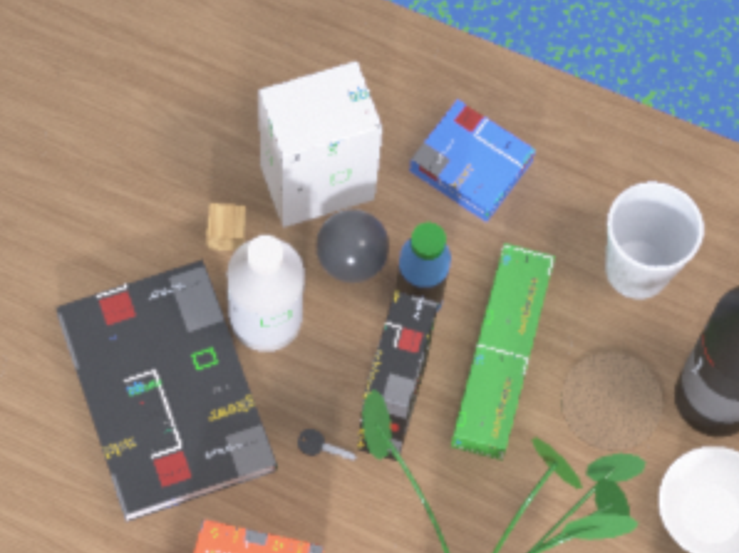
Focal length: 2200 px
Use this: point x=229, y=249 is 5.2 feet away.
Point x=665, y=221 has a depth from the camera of 5.1 feet.
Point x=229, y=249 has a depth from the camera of 5.2 feet.
